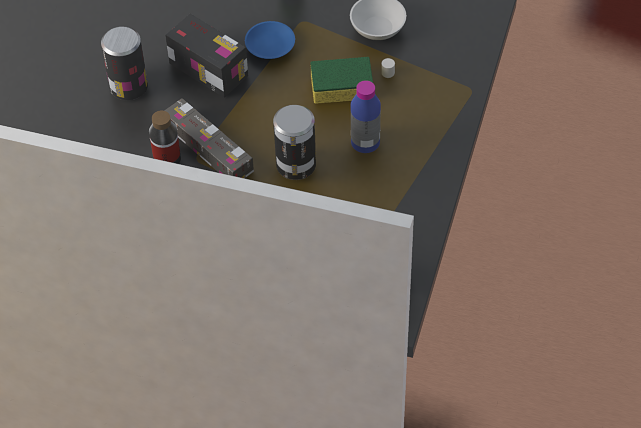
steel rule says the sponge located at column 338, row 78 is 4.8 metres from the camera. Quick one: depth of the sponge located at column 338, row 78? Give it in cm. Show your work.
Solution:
Depth = 480.0 cm (your figure)
There's nothing to calculate: the depth is 480.0 cm.
